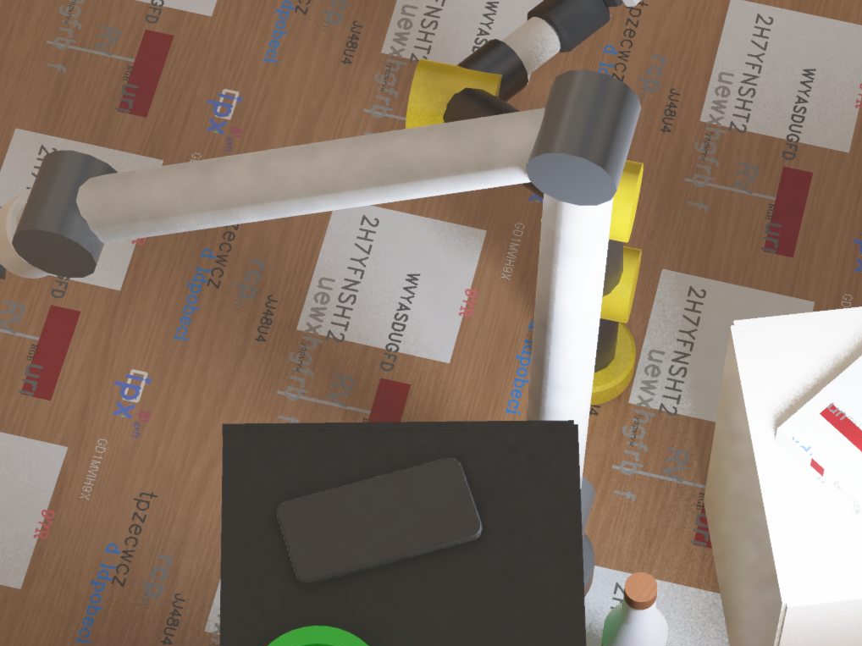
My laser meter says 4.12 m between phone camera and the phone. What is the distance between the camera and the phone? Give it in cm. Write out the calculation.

Distance = 412.0 cm (given)
So the depth is 412.0 cm.
